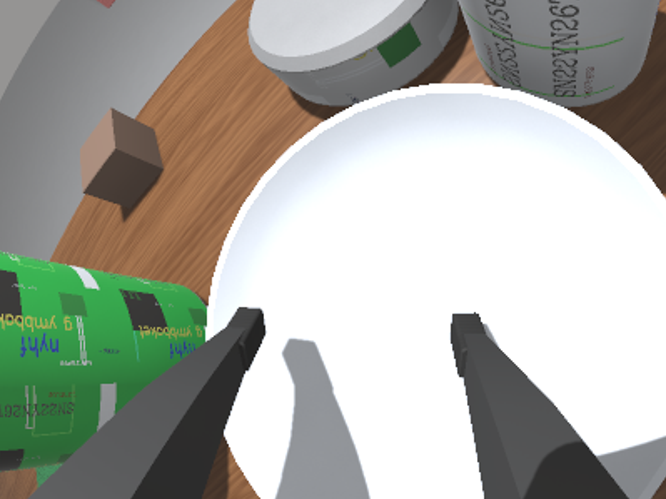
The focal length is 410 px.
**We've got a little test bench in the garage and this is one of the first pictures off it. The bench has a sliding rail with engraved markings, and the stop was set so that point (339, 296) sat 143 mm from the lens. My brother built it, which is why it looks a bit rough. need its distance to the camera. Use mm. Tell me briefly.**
The camera is 143 mm from point (339, 296).

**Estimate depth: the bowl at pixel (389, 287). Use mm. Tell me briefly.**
135 mm from the camera.

